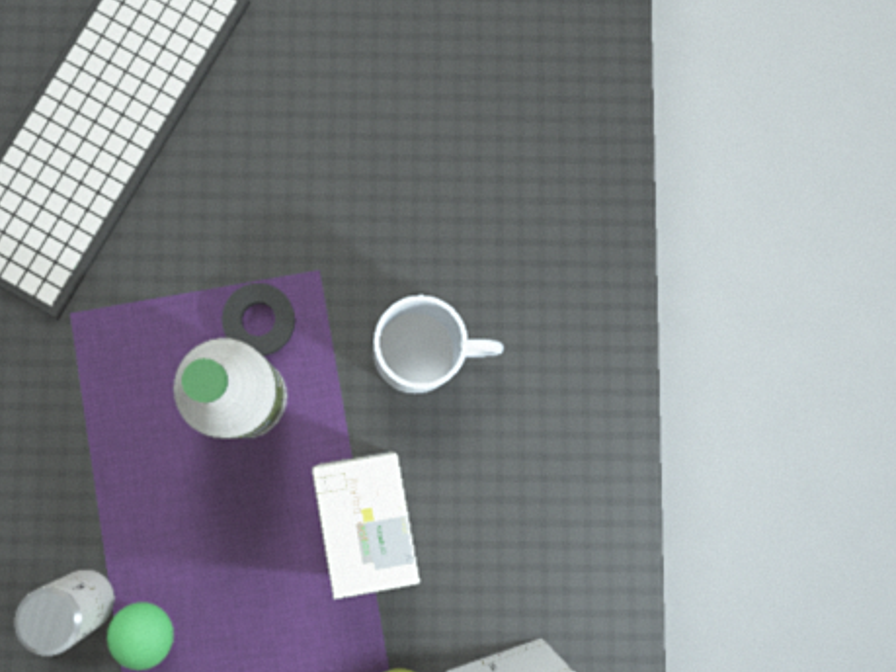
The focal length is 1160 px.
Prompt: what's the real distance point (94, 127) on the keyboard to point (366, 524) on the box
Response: About 18.3 in

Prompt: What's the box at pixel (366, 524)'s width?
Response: About 2.6 in

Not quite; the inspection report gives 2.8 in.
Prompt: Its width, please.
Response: 2.8 in

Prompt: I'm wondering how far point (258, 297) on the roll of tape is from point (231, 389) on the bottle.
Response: About 11 in

